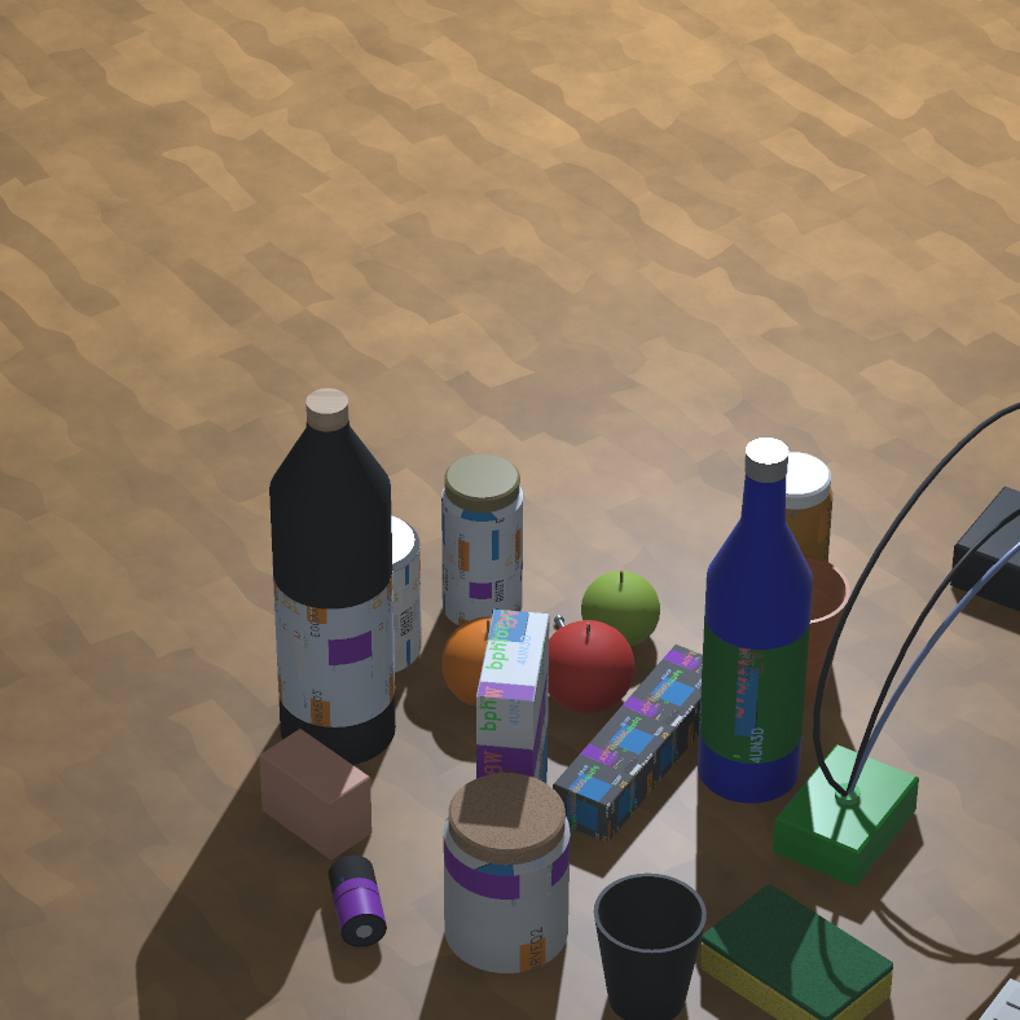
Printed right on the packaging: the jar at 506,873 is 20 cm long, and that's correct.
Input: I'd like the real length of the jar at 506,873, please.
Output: The answer is 20 cm.
